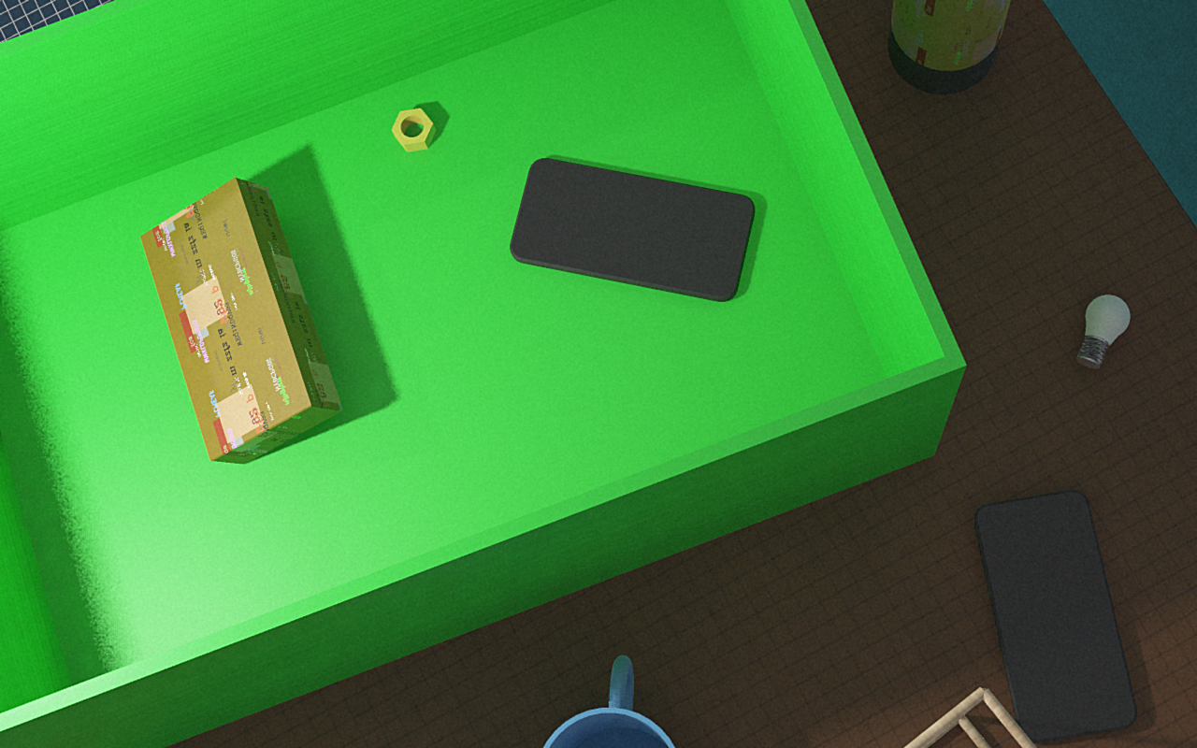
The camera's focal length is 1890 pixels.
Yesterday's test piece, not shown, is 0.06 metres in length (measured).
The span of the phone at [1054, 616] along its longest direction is 0.155 metres.
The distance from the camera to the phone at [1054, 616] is 1.212 metres.
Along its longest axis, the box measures 0.177 metres.
